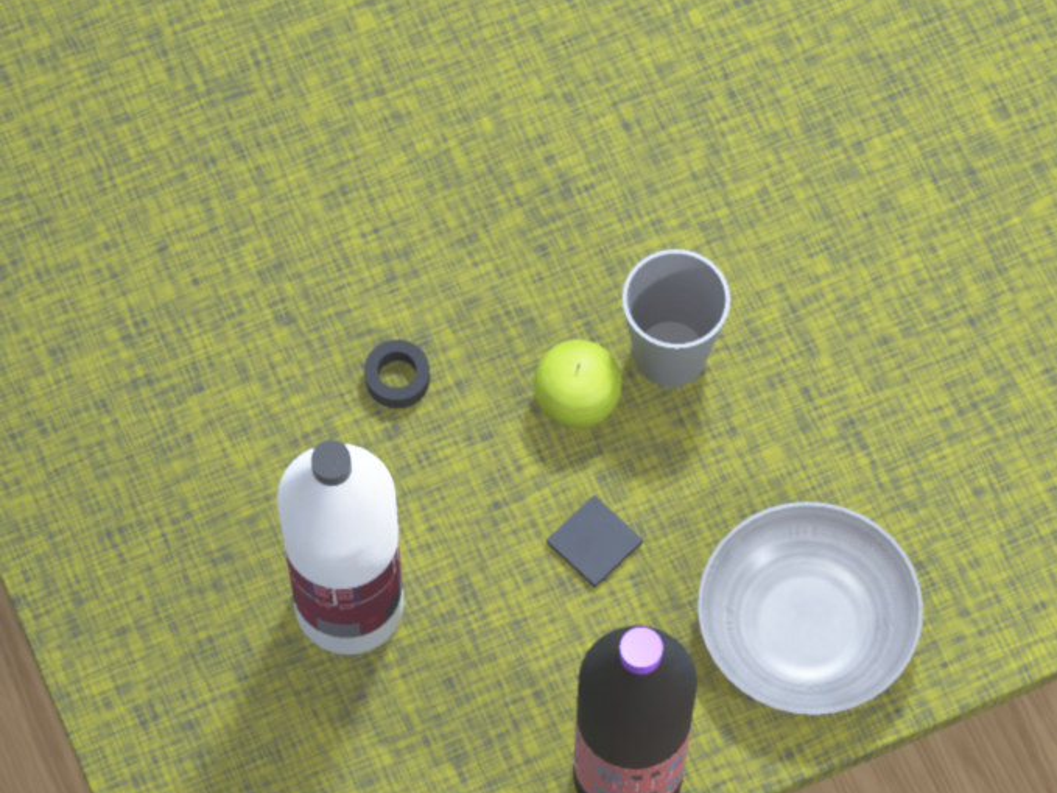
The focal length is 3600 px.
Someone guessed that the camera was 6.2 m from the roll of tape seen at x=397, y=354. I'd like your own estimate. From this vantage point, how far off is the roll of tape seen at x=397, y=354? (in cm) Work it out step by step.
True span ≈ 5.2 cm
Endpoints: (365, 373), (428, 373)
Span in the image = 428 - 365 = 63 px
Depth = focal length * true span / span in the image = 3600 * 5.2 / 63 = 297.1 cm
